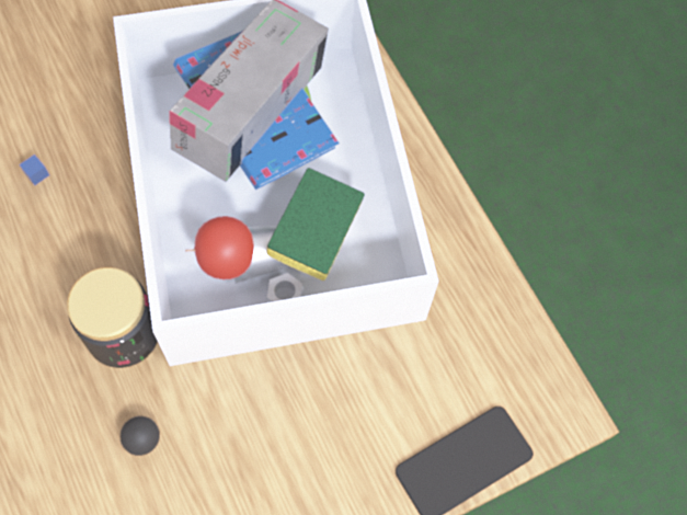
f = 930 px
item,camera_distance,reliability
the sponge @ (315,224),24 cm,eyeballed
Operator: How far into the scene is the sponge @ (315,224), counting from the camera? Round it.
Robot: 105 cm
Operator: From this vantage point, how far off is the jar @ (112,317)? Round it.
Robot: 97 cm
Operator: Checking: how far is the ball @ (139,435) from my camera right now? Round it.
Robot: 99 cm
